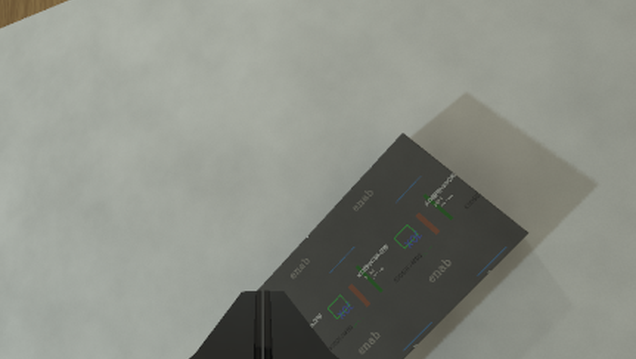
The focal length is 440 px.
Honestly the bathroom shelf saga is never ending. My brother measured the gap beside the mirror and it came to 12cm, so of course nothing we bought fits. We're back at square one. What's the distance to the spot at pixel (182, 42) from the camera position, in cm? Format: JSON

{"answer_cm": 32.8}

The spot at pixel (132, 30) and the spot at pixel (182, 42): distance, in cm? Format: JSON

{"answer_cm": 5.2}

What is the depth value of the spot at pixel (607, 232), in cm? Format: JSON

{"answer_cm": 24.2}

